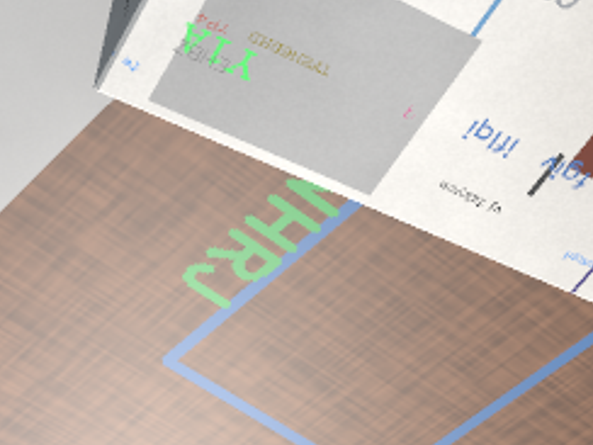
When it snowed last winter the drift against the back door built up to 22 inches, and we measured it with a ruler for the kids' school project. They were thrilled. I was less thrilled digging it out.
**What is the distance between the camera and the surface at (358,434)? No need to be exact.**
about 13 inches

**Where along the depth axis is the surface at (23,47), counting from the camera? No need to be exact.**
about 10 inches

